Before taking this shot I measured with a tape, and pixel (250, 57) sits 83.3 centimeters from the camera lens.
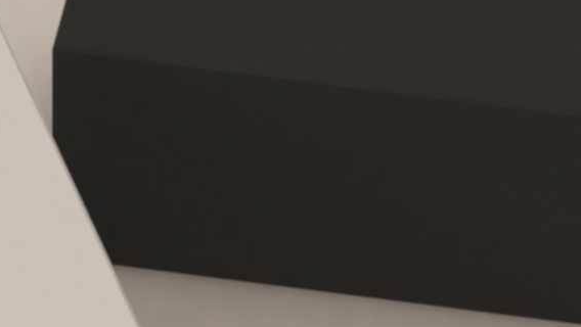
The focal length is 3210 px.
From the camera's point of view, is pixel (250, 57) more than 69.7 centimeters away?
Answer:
yes
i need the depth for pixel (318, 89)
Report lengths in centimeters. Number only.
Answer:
83
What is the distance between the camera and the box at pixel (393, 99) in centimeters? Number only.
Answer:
82.9
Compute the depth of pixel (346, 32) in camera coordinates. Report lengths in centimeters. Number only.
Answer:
84.2
